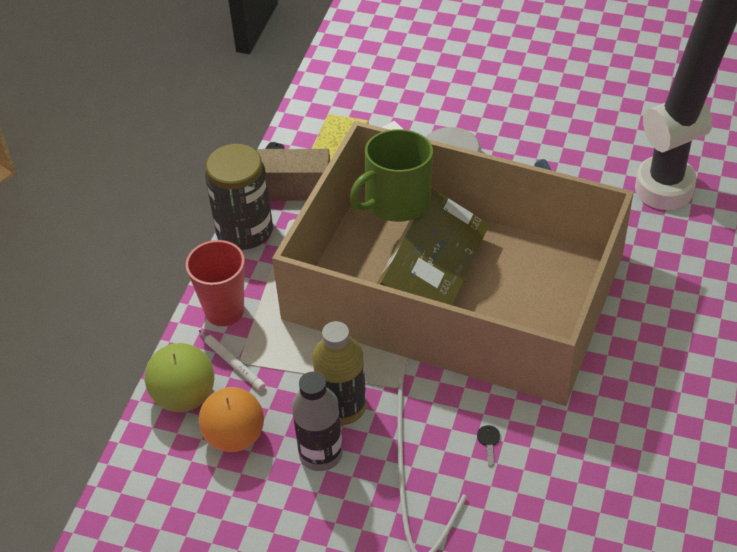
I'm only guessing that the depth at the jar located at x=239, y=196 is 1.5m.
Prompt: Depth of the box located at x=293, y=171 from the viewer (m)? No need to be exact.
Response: 1.8

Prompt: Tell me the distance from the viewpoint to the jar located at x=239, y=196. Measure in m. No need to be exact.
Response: 1.7

